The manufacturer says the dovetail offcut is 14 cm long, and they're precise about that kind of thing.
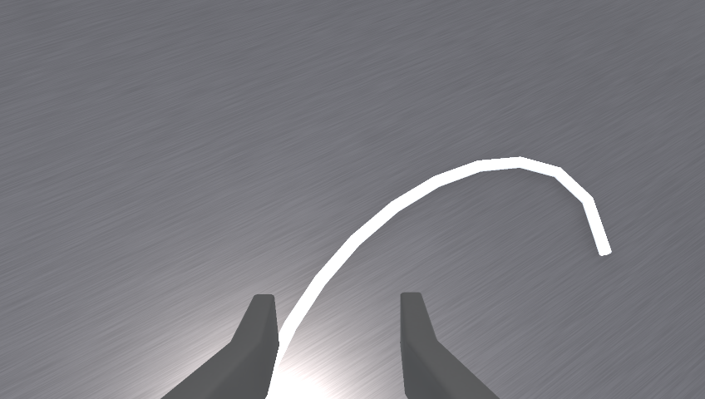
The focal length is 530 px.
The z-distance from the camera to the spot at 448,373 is 12 cm.
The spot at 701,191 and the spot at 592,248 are 7 cm apart.
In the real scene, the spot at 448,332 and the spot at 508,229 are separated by 5 cm, point to point.
